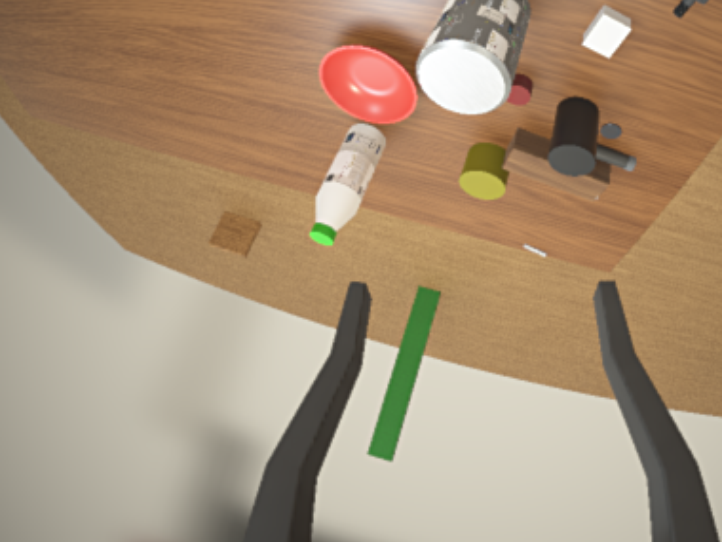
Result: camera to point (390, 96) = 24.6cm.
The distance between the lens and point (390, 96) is 24.6cm.
